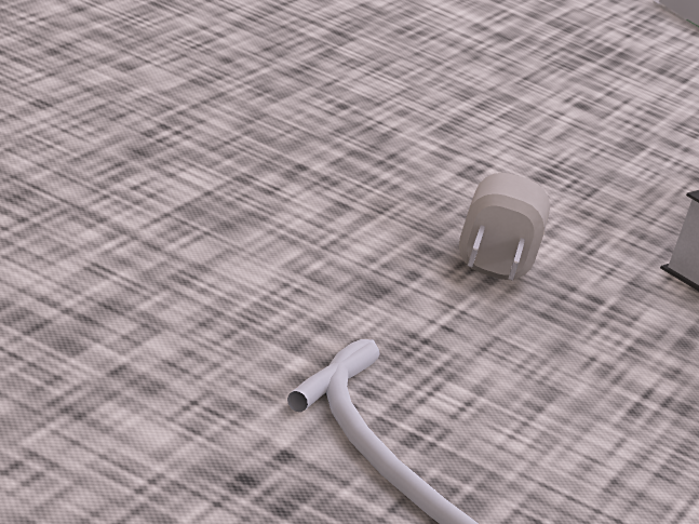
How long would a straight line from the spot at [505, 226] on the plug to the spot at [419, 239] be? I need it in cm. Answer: Roughly 3.3 cm.
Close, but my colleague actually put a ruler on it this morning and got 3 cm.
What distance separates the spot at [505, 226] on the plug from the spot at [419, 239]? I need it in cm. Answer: 3 cm.
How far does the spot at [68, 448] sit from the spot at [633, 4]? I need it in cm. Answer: Roughly 45.9 cm.
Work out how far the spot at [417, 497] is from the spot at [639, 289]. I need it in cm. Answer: Roughly 16.1 cm.
